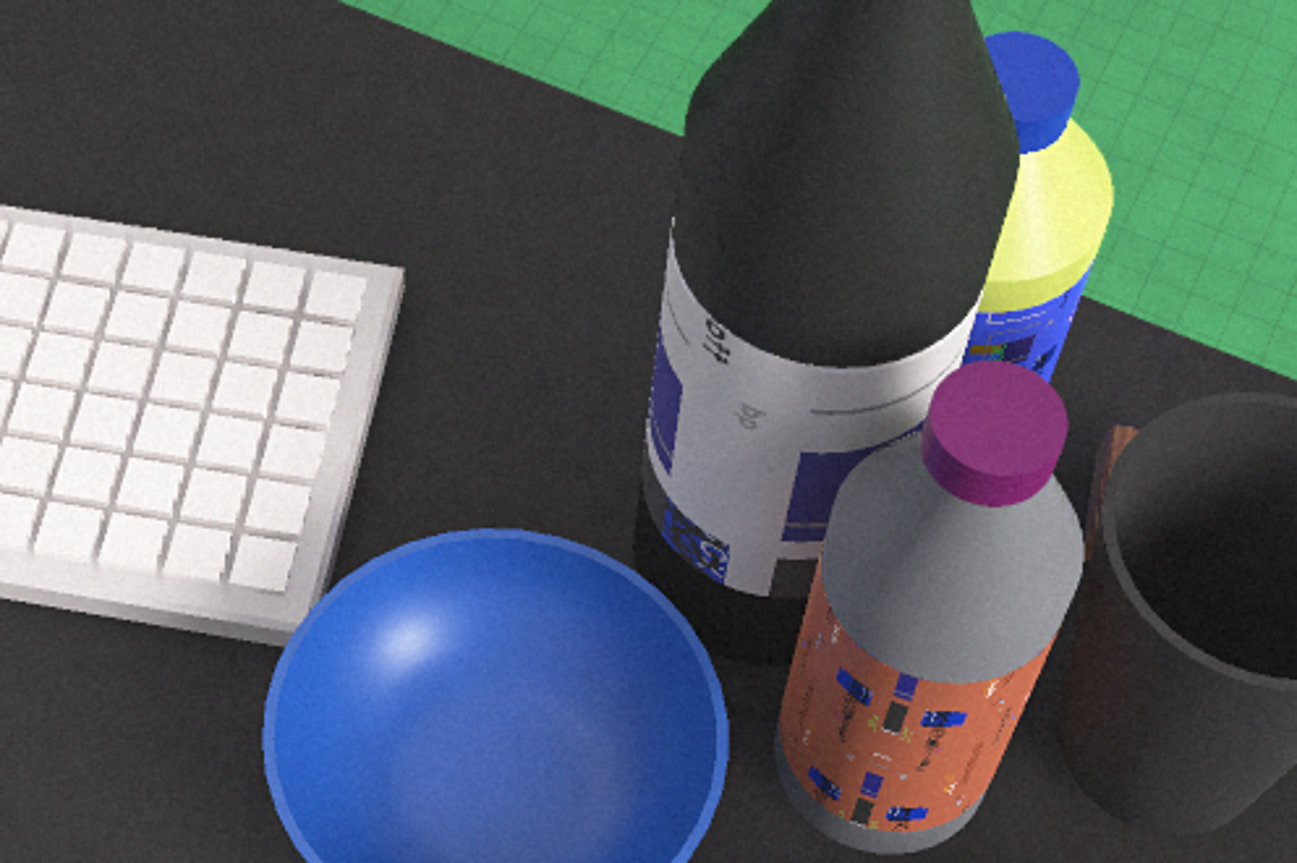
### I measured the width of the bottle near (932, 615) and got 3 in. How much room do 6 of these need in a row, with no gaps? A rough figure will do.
18 in

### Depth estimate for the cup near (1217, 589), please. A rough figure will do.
about 35 in

